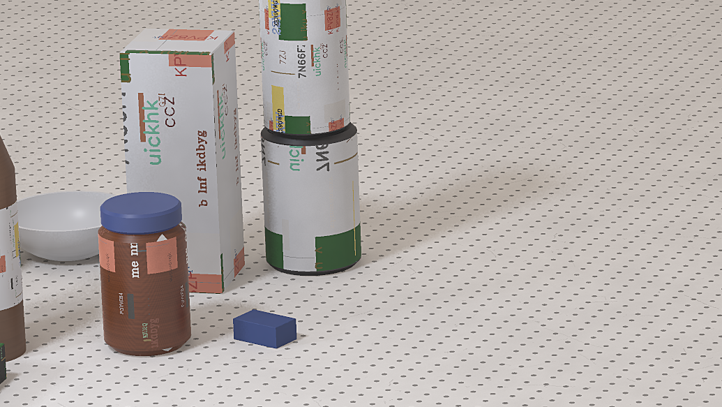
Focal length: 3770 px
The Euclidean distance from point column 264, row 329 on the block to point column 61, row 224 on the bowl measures 0.32 m.
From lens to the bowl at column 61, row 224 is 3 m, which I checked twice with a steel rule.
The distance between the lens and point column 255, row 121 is 3.3 m.
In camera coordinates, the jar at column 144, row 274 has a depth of 2.71 m.
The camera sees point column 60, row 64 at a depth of 3.51 m.
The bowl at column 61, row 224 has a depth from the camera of 3 m.
